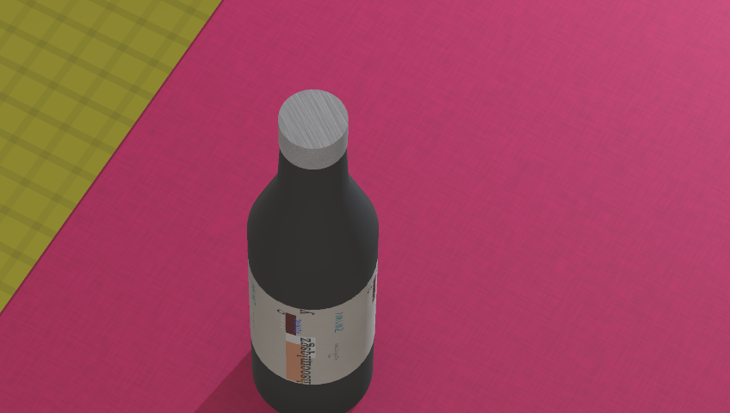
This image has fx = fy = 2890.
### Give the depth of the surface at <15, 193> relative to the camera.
Approximately 234 centimeters

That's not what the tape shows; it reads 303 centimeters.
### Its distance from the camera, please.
303 centimeters

